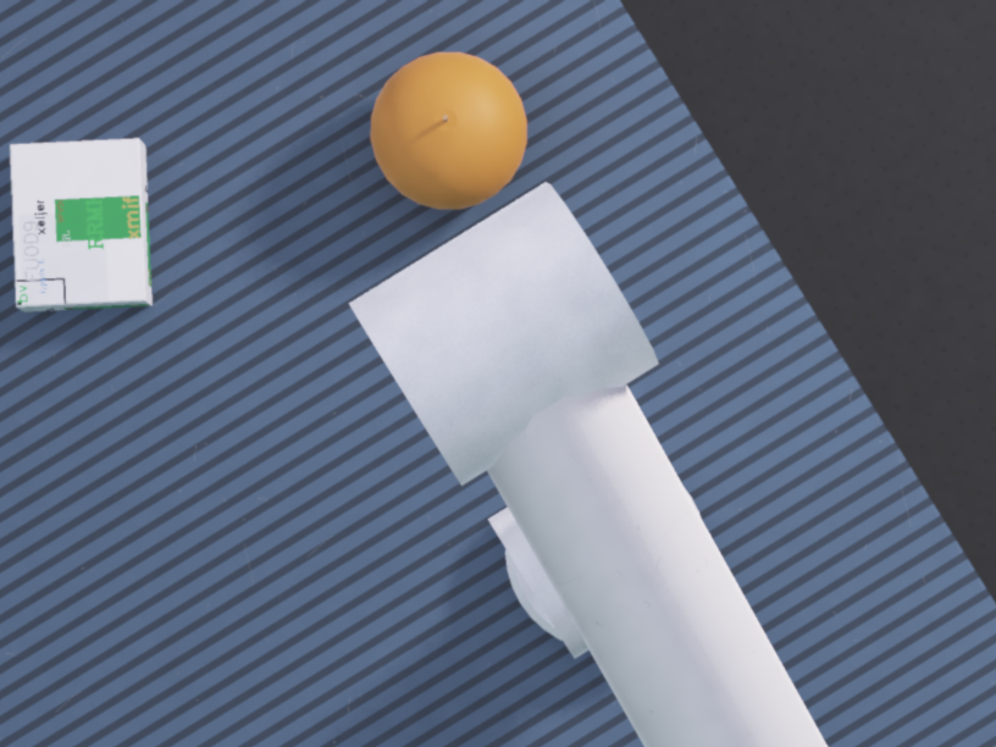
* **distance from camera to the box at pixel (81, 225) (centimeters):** 193
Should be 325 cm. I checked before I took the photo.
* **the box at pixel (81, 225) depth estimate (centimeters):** 325
